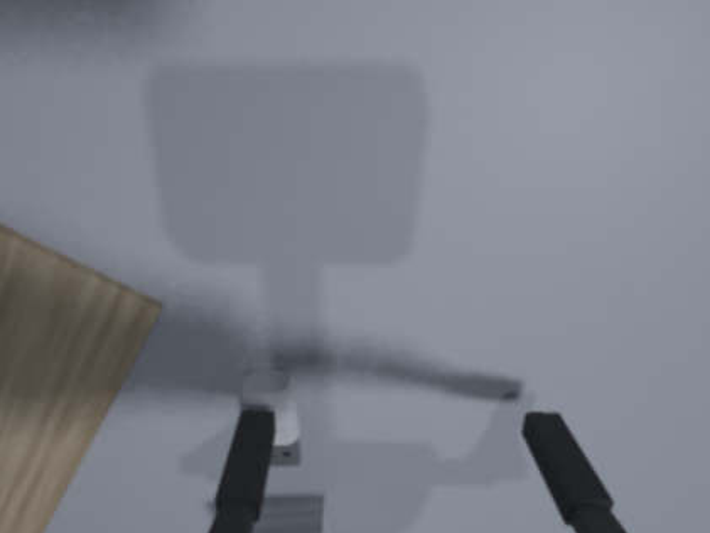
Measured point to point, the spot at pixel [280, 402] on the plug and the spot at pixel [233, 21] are 0.089 meters apart.
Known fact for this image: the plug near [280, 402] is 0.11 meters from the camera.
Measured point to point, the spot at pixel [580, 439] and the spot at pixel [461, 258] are 0.068 meters apart.
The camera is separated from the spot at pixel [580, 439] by 0.128 meters.
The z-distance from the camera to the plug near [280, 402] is 0.11 meters.
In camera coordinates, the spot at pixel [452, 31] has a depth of 0.08 meters.
